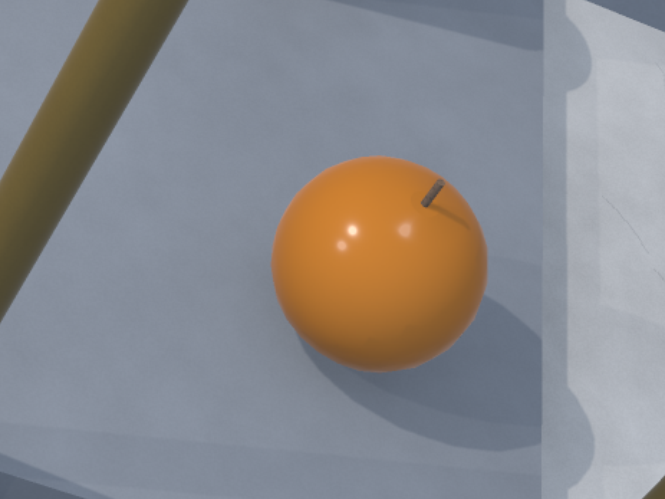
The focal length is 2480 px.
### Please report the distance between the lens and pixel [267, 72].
31.4 inches

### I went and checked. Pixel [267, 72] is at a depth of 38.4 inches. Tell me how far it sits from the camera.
38.4 inches

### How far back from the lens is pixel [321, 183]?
34.3 inches

